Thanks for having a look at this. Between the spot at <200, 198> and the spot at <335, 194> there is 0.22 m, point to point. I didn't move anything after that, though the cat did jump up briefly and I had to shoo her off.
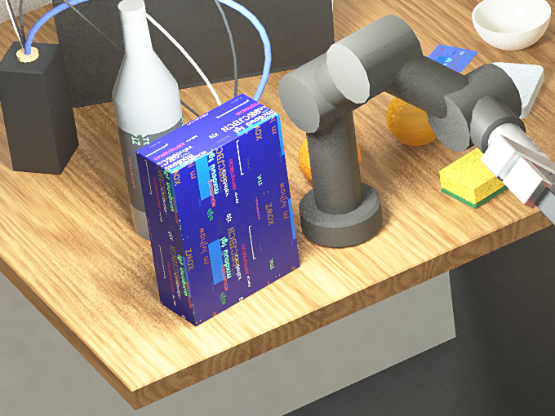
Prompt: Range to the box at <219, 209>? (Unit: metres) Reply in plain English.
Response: 4.13 m.

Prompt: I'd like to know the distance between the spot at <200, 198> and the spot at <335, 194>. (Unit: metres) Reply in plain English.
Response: I get 0.22 m.

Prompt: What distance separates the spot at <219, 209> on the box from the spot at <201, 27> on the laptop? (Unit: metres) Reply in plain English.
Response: 0.45 m

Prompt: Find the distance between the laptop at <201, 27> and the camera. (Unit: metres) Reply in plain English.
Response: 4.51 m from the camera.

